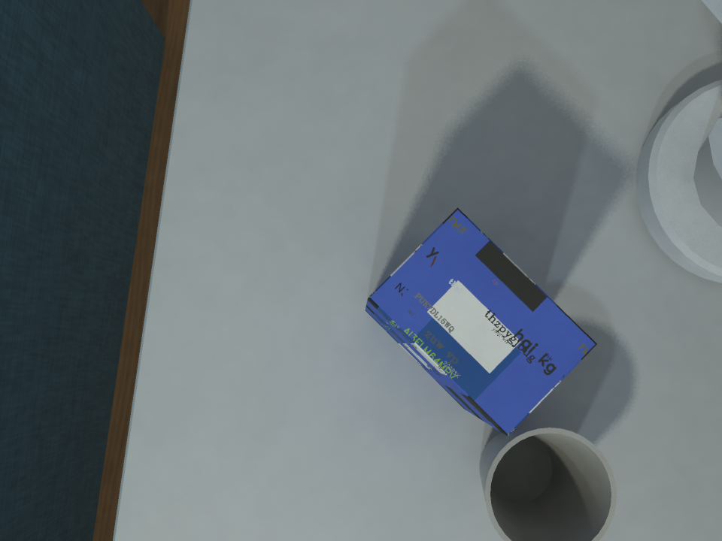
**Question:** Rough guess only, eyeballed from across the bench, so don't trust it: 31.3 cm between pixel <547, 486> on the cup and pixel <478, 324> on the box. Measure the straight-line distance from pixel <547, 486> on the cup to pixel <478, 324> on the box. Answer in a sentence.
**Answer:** As the crow flies, pixel <547, 486> on the cup to pixel <478, 324> on the box is 22 cm.

